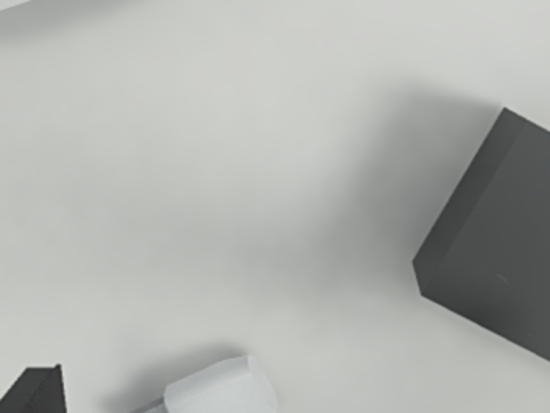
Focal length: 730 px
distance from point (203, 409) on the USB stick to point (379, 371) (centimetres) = 4
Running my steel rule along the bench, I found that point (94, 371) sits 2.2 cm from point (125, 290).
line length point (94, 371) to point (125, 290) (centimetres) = 2.2
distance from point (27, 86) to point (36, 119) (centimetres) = 0.7
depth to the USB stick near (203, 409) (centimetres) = 16
